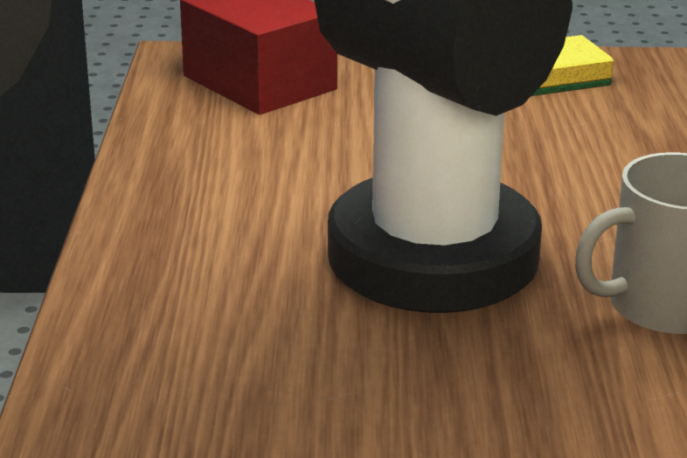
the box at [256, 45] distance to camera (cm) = 114.6
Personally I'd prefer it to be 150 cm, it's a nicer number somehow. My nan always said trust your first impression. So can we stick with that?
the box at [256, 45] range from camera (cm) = 114.6
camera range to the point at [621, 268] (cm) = 90
